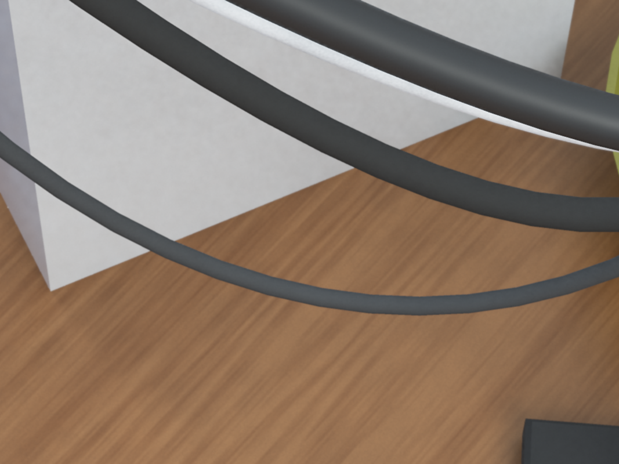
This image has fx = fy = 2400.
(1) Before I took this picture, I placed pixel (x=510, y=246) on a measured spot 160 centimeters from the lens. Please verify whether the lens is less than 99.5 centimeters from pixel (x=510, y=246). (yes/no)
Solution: No.
